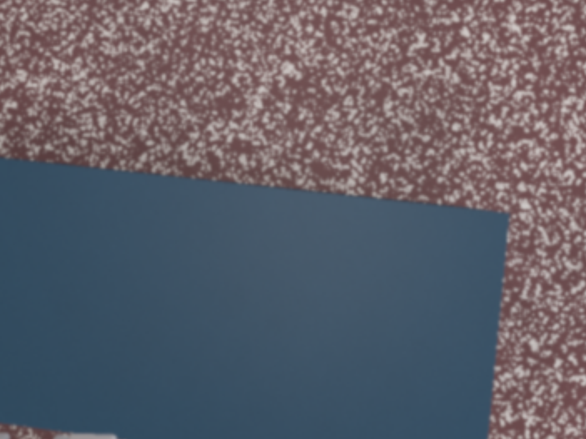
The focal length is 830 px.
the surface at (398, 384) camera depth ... 15.6 centimetres.
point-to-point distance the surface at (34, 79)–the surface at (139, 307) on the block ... 9.3 centimetres.
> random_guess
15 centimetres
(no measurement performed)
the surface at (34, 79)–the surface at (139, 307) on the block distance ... 9.3 centimetres.
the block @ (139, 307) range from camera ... 16.1 centimetres.
